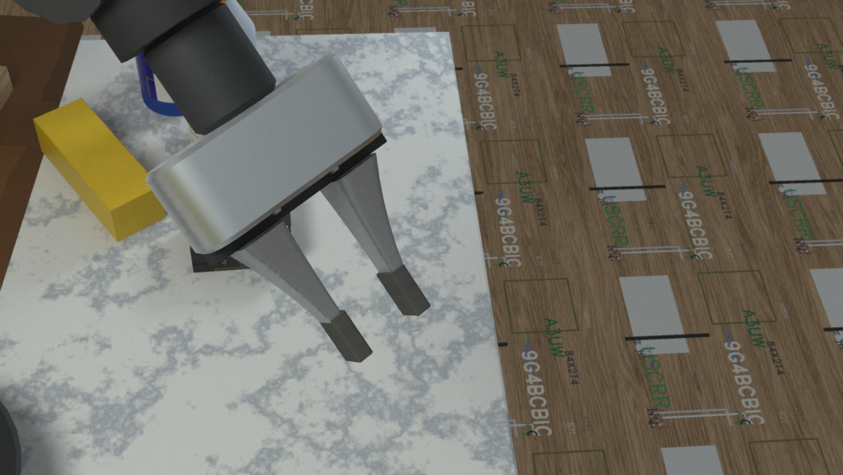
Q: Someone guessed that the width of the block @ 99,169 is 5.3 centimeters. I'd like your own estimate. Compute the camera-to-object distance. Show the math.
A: Real size ≈ 5.0 cm
Opposite edges: (73, 189), (125, 146)
Apparent size = sqrt((125 - 73)^2 + (189 - 146)^2) = 67 px
Focal length ≈ 1220 px
Depth = focal length * real size / apparent size = 1220 * 5.0 / 67 = 91.0 cm
